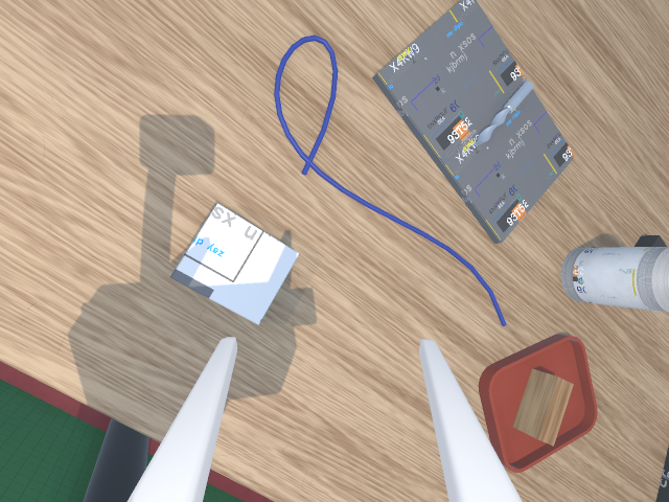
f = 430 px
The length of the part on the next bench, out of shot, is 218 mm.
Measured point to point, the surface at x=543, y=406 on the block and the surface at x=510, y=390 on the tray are 33 mm apart.
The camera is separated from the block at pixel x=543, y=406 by 433 mm.
